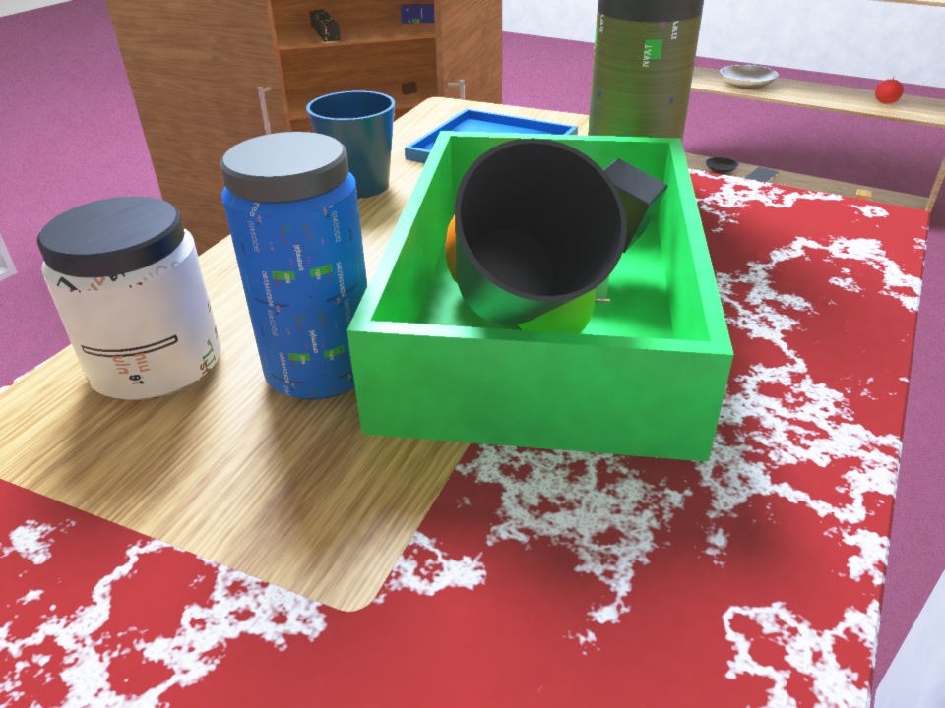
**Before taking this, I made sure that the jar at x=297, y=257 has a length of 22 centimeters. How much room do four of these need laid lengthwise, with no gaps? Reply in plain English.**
Going by the figure you gave, it's 88 centimeters.

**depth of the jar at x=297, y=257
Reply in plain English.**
Depth: 56.4 centimeters.

